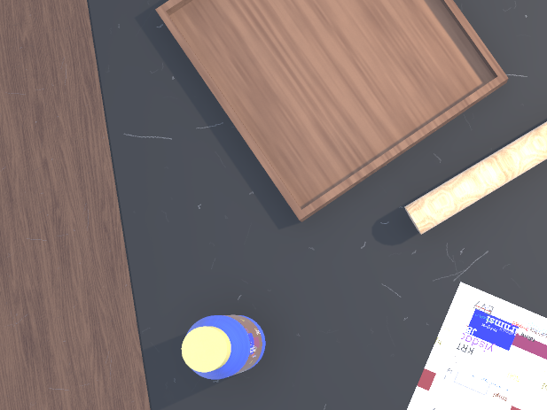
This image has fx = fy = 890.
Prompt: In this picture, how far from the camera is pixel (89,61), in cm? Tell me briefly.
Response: 145 cm from the camera.

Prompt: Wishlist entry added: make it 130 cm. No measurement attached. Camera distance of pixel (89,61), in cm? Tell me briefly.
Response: Approximately 145 cm.

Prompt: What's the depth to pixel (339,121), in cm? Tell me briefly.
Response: Around 70.5 cm.

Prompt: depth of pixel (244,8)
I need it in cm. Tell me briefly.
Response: The depth is 72.7 cm.

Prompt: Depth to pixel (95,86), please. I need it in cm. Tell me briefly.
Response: About 144.3 cm from the camera.

